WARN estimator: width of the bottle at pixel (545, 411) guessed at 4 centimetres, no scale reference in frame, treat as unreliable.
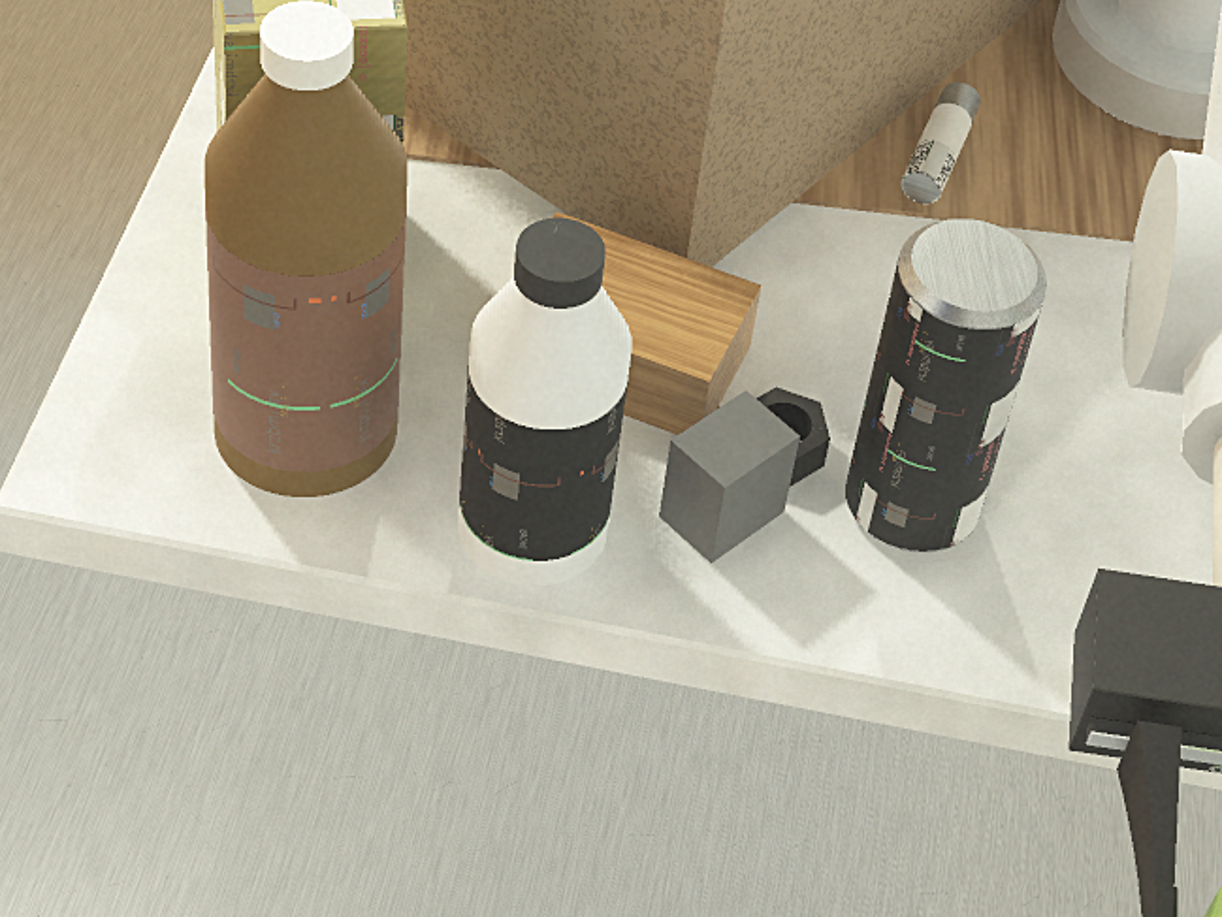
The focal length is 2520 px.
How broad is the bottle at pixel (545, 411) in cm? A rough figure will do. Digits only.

5

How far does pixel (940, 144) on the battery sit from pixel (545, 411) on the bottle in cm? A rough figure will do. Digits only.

30

